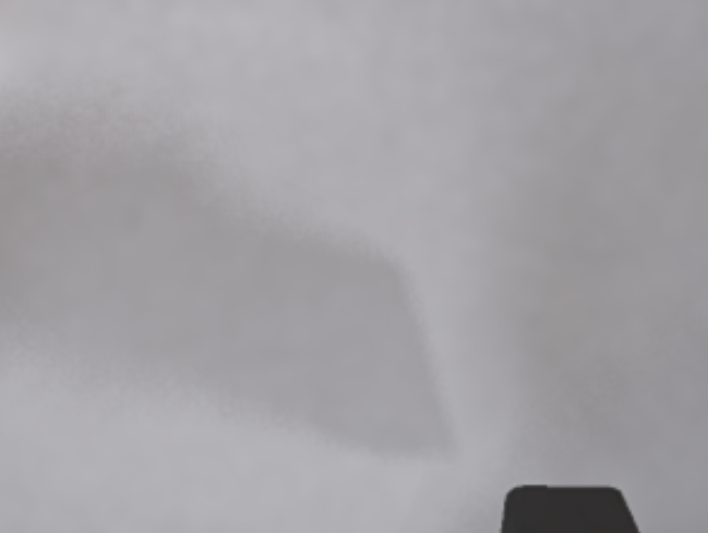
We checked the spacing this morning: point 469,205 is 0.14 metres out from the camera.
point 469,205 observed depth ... 0.14 metres
